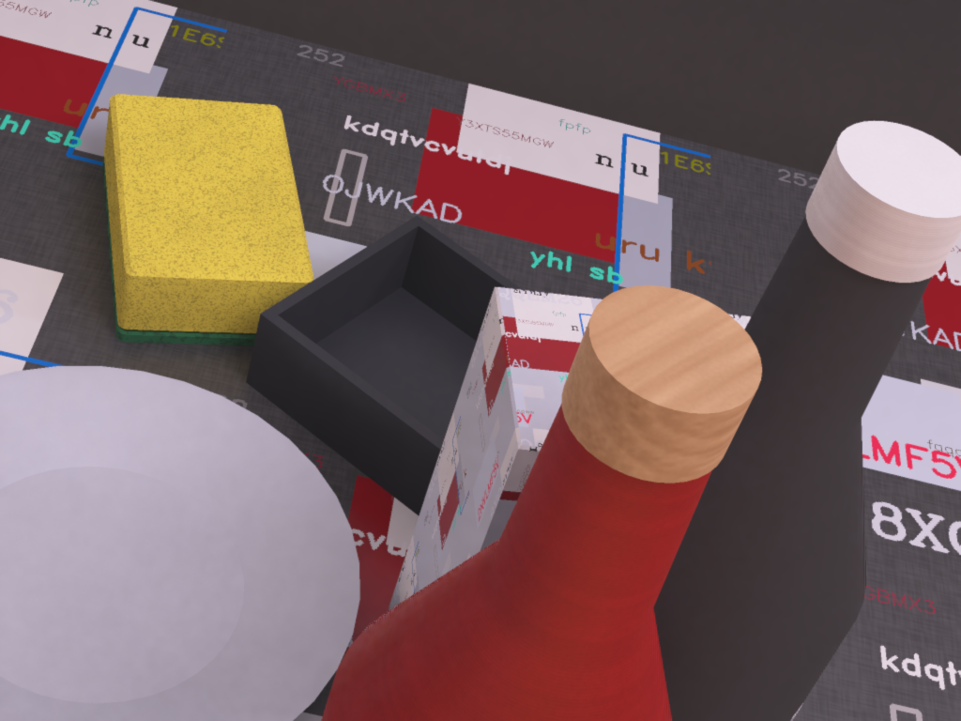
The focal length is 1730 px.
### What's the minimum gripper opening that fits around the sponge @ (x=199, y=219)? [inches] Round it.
3 inches.

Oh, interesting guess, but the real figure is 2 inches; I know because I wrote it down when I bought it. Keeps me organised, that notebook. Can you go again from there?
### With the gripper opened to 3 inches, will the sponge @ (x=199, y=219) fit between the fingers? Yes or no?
Yes.

